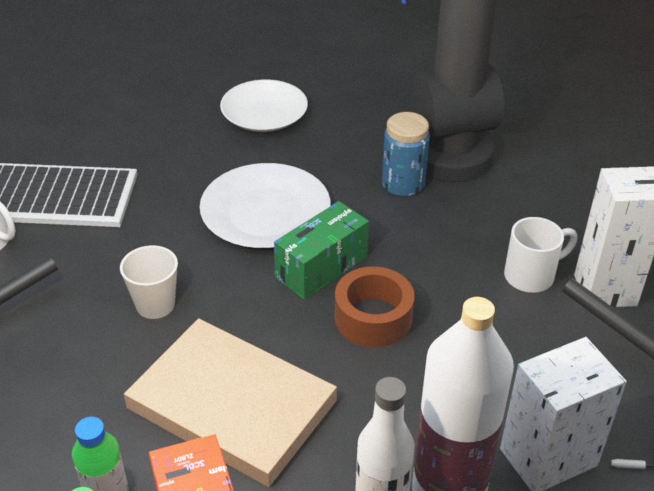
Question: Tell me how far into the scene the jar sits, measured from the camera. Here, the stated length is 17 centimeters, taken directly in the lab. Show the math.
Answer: Real size = 17.0 cm (your figure)
Endpoints: (401, 195), (409, 112)
Size in pixels = sqrt((409 - 401)^2 + (195 - 112)^2) = 83 px
Focal length ≈ 960 px
Depth = focal length * real size / size in pixels = 960 * 17.0 / 83 = 196.6 cm
